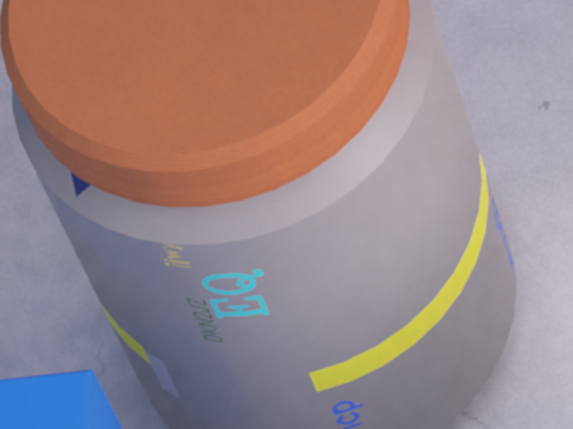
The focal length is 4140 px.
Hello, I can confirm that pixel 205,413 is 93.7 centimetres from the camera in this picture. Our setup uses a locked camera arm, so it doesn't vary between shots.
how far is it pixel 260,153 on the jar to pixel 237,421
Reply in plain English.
Straight line: 10.7 centimetres.
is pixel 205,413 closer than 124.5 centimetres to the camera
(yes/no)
yes
